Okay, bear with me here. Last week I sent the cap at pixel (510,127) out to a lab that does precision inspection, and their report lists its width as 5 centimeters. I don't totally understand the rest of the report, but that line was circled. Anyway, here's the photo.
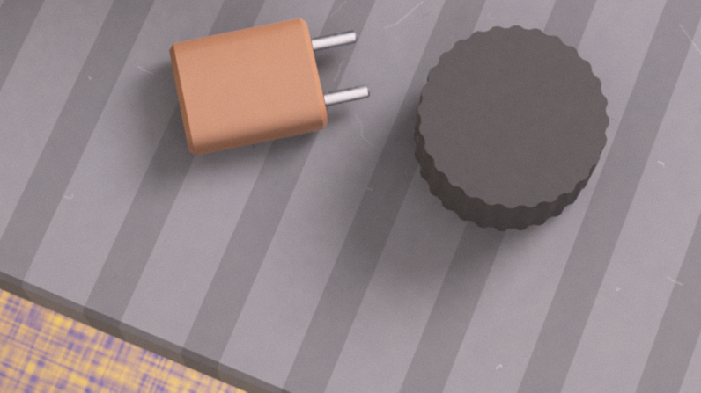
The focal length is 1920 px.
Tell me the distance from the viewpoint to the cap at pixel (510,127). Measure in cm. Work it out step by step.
Actual size = 5.0 cm (from the question)
Edge pixels: (418, 113), (605, 144)
Size in the image = √((605 - 418)² + (144 - 113)²) = 190 px
Distance from the camera = focal length × actual size / size in the image = 1920 × 5.0 / 190 = 50.5 cm
